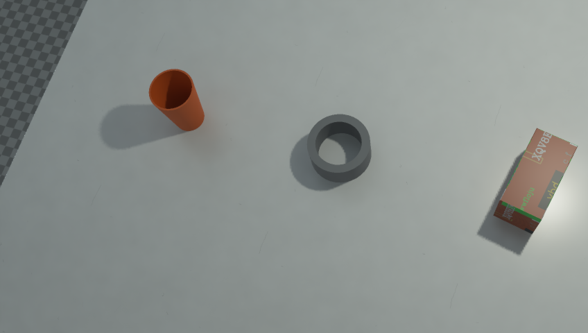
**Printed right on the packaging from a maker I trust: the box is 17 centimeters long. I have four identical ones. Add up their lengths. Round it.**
68 centimeters

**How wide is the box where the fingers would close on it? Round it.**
7 centimeters

